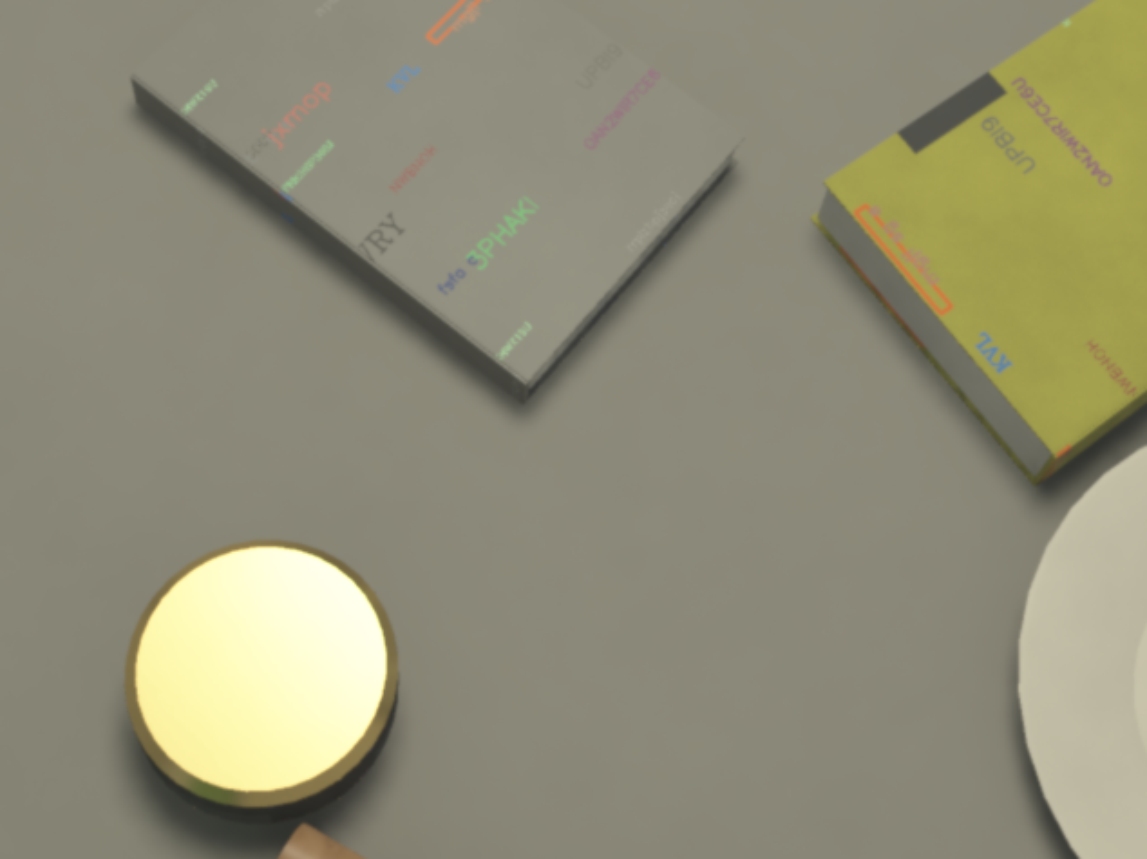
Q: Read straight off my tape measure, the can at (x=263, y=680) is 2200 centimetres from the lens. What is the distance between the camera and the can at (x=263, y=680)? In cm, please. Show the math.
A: 2200 centimetres can't be right, so I'll go by the picture.
True size ≈ 8.4 cm
Opposite edges: (125, 682), (397, 682)
Size in the image = 397 − 125 = 272 px
Focal length ≈ 2350 px
Distance from the camera = focal length × true size ÷ size in the image = 2350 × 8.4 ÷ 272 = 72.6 cm
